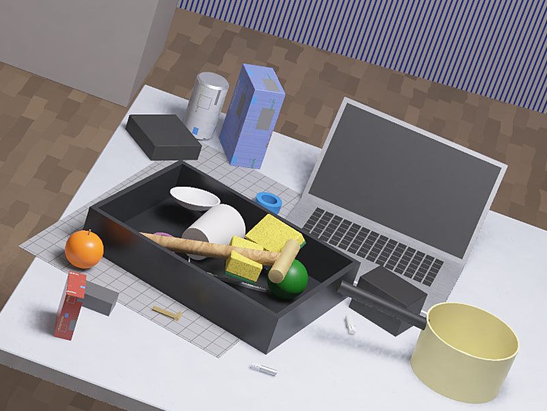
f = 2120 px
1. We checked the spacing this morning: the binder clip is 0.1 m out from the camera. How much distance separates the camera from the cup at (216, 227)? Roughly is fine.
approximately 3.7 m
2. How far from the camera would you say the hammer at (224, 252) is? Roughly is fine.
approximately 3.7 m
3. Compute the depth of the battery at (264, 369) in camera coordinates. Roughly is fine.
approximately 3.5 m
